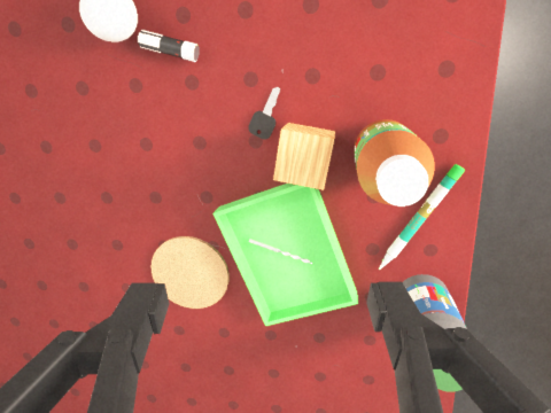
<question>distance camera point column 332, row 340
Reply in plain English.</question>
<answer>Approximately 15.9 inches.</answer>
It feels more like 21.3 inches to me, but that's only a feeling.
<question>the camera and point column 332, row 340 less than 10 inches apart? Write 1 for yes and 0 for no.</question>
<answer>0</answer>
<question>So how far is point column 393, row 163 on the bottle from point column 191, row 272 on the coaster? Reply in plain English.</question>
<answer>The distance is about 10.3 inches.</answer>
